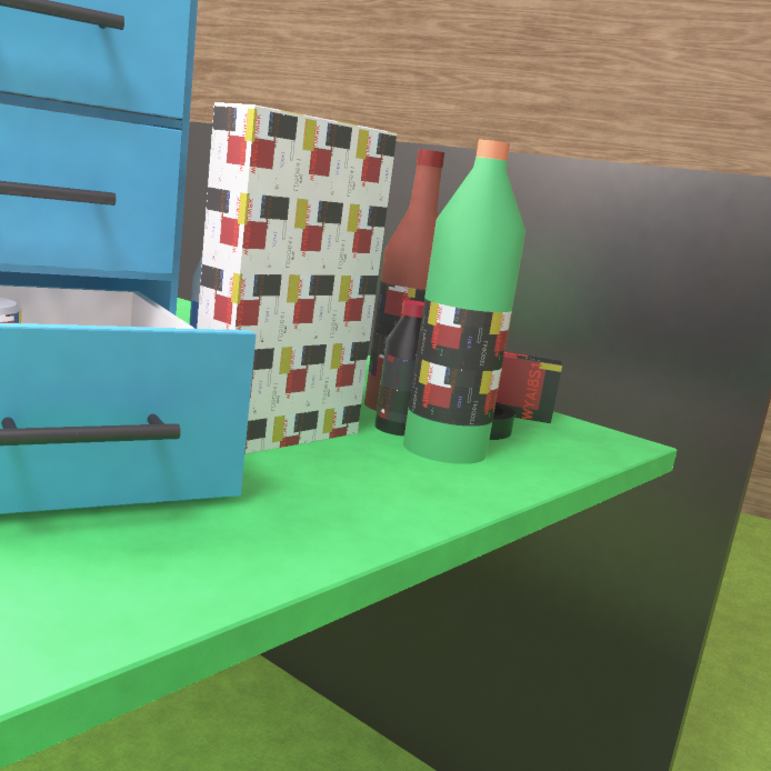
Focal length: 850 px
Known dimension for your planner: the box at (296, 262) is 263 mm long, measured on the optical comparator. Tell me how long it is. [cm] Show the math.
Actual size = 26.3 cm (from the question)
Answer: 26.3 cm
